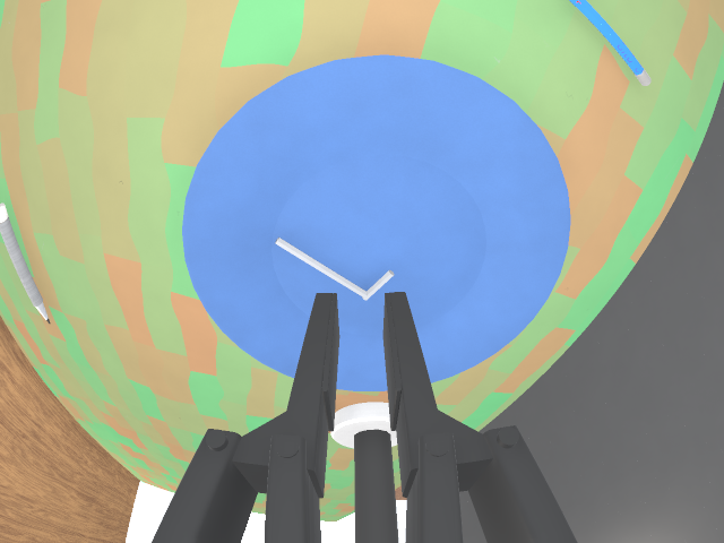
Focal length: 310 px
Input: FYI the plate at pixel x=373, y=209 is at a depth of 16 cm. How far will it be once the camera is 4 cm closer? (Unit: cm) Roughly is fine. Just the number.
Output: 12
